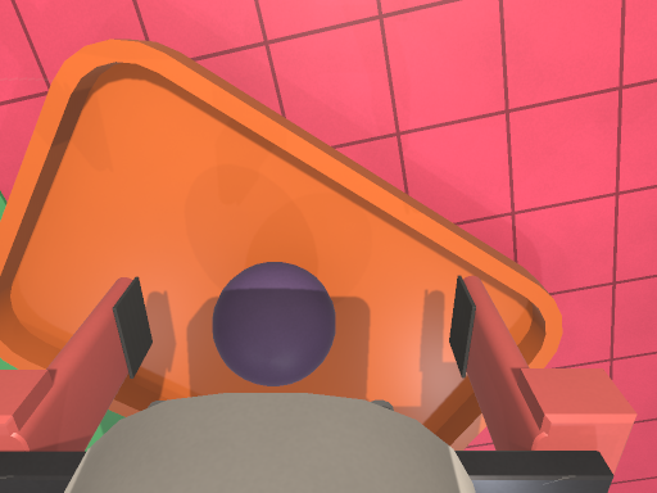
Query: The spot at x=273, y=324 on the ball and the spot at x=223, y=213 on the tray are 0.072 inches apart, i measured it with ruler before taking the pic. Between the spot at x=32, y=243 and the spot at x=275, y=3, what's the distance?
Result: 4.9 inches
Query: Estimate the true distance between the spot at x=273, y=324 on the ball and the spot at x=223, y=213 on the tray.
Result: About 2 inches, going by the photo. Is 0.072 inches a typo?
